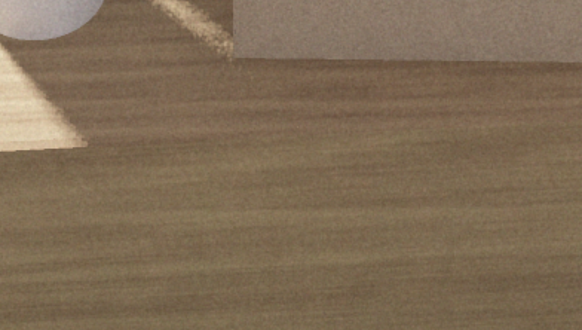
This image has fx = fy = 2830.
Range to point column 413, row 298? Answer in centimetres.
109
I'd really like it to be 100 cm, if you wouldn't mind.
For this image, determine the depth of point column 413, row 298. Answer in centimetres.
109
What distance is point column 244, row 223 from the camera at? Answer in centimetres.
104.2
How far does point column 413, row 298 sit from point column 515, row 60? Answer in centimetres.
11.9
